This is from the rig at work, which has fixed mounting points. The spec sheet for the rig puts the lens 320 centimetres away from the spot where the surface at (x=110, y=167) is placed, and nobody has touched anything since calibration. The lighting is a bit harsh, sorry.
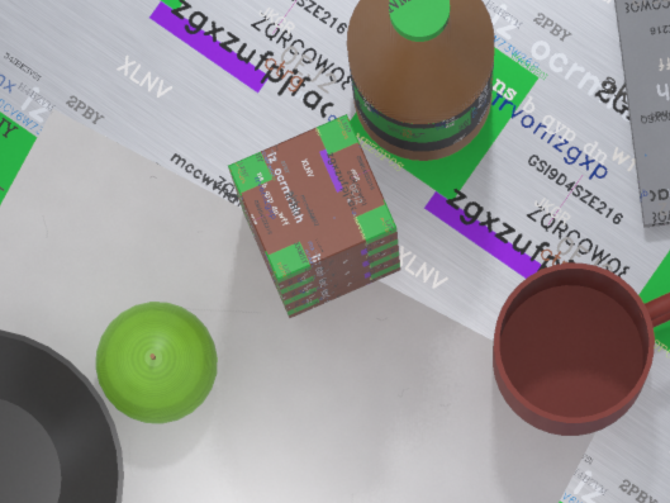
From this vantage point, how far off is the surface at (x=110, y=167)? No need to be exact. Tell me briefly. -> Using the given value, 320 centimetres.
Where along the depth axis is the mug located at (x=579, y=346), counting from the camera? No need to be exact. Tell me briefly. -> Depth: 318 centimetres.
